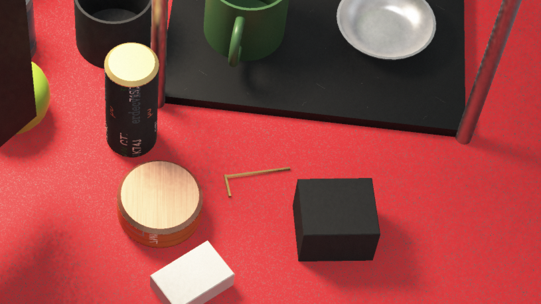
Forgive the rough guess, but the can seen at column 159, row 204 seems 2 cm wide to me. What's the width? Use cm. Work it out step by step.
Depth ≈ 132.3 cm
Edge pixels: (117, 204), (202, 204)
Size in the image = 202 − 117 = 85 px
Focal length ≈ 1350 px
Physical size = depth × size in the image ÷ focal length = 132.3 × 85 ÷ 1350 = 8.3 cm
